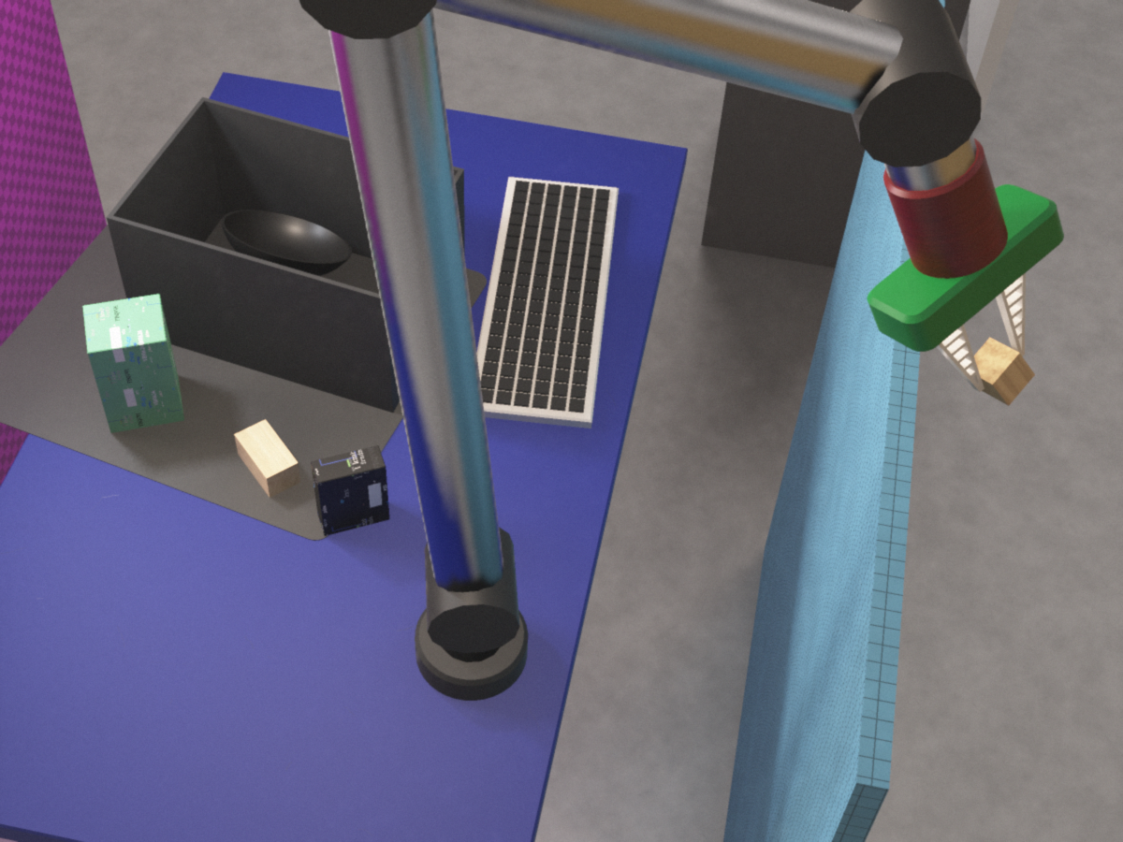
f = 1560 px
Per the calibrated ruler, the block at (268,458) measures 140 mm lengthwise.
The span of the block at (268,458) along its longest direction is 140 mm.
